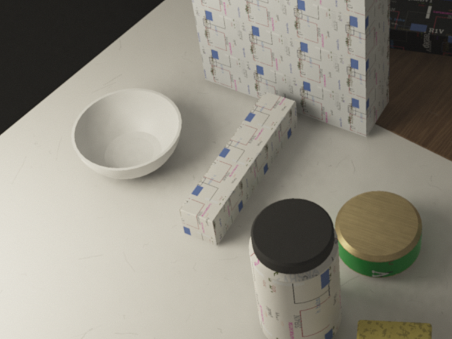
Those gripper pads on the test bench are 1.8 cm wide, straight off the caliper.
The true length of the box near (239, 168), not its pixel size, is 18.3 cm.
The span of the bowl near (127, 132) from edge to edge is 11.5 cm.
